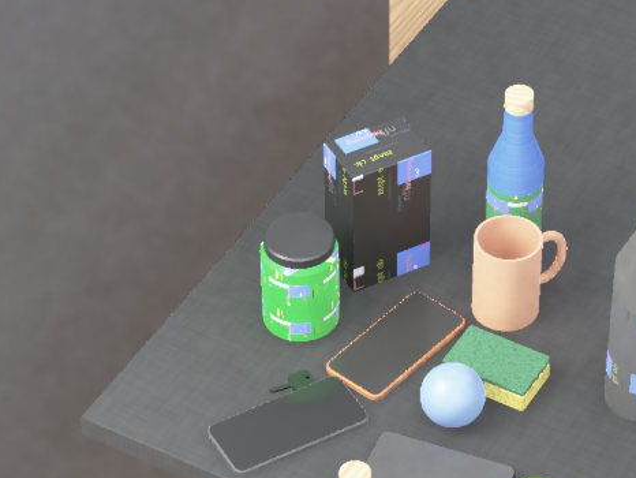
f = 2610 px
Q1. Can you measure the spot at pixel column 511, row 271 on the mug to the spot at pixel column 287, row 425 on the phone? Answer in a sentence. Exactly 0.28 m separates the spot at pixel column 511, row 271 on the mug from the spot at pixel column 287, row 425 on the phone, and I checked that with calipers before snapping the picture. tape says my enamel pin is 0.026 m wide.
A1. That's given as 0.28 m.

